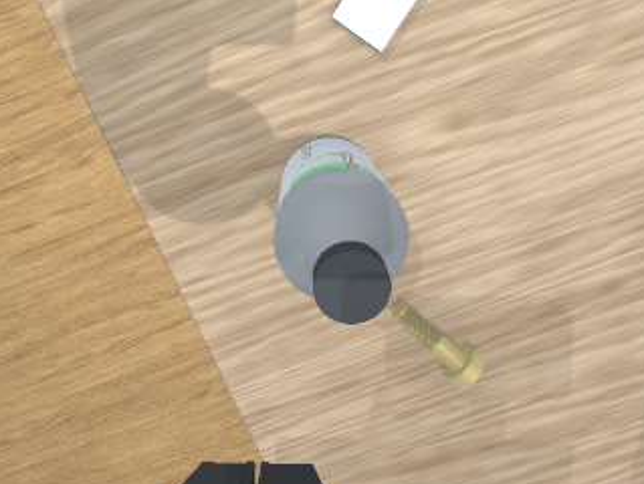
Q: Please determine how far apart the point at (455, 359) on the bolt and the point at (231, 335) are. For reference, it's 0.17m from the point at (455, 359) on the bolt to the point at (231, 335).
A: 0.17m
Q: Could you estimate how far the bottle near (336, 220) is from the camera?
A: 0.252m
